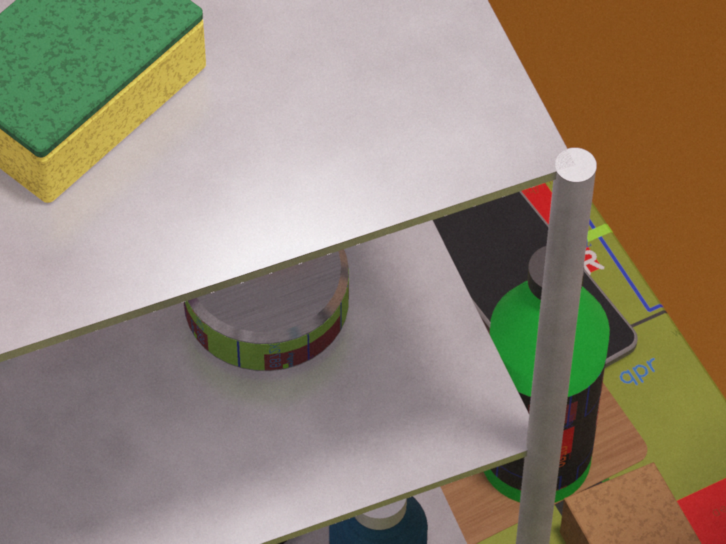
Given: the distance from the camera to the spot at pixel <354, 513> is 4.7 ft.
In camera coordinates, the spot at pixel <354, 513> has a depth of 4.7 ft.
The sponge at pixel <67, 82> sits 4 ft from the camera.
